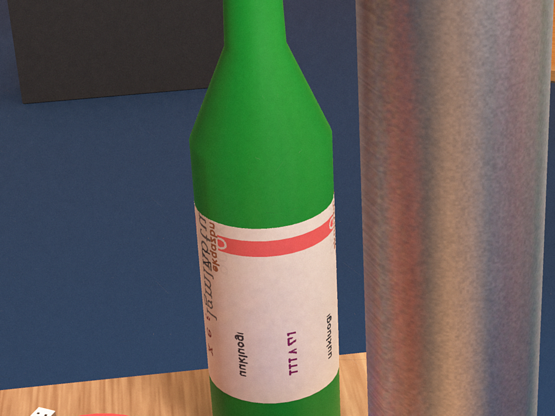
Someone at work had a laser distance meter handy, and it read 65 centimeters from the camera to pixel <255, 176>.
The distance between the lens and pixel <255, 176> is 65 centimeters.
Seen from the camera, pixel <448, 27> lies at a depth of 33.8 centimeters.
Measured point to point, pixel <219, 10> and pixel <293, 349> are 260 centimeters apart.
